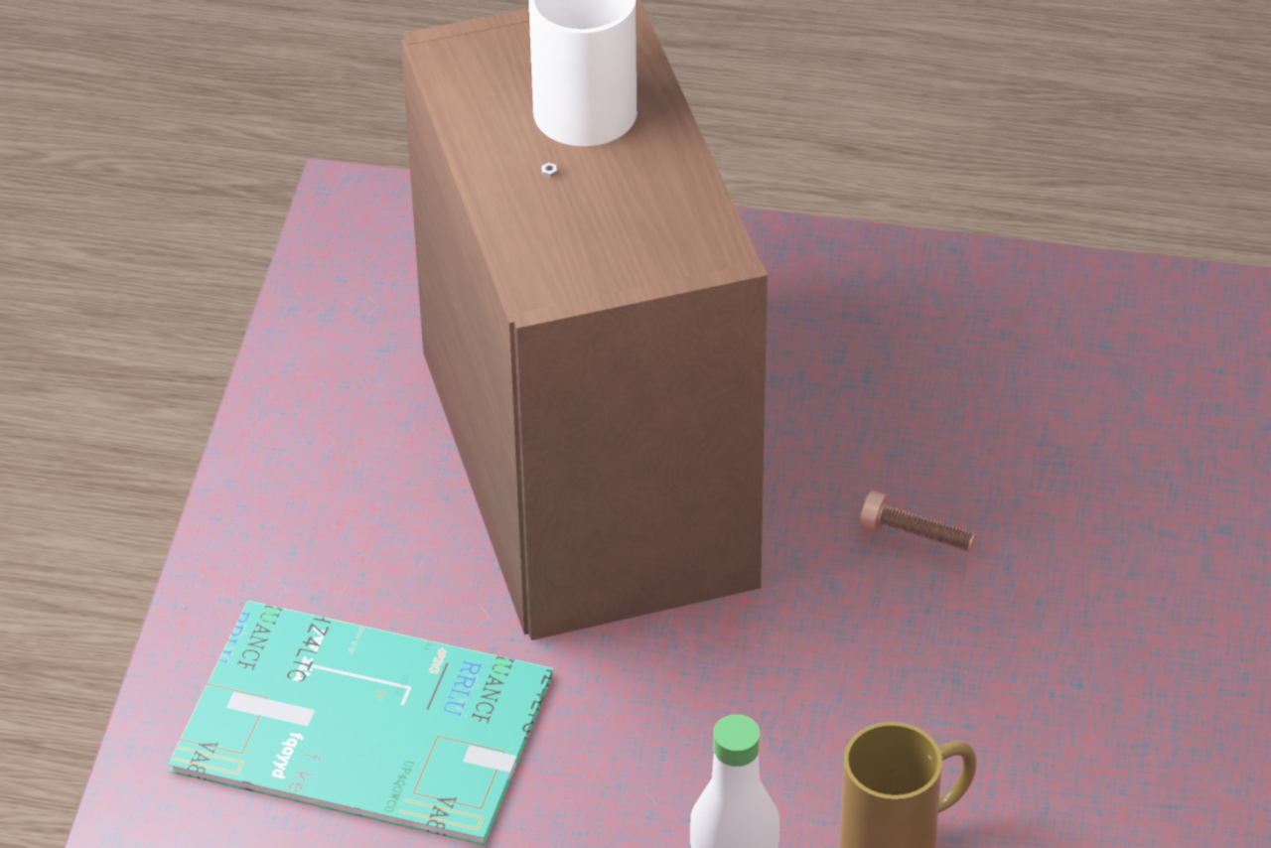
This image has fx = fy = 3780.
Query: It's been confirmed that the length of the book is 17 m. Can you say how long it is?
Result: Roughly 0.24 m. The 17 m figure must have the wrong number or unit.
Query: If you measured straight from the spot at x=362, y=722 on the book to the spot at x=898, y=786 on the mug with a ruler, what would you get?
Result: 0.4 m.
